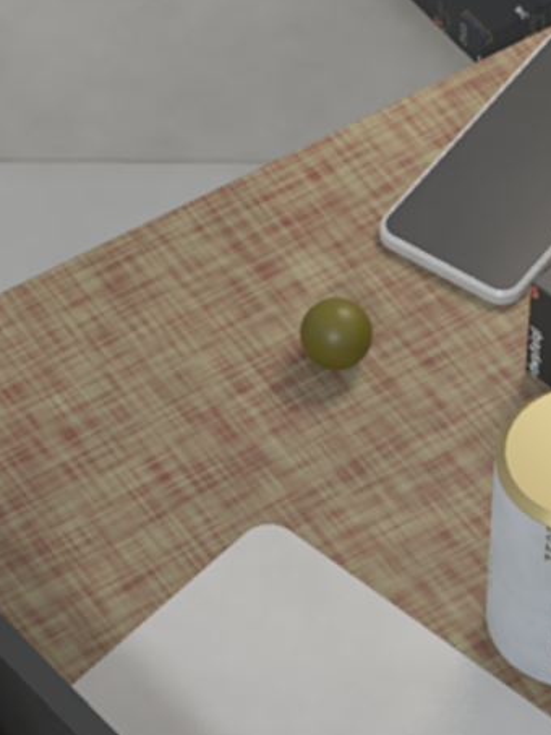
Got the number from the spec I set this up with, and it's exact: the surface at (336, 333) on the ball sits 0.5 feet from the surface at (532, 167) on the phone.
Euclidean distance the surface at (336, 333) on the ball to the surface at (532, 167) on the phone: 0.5 feet.
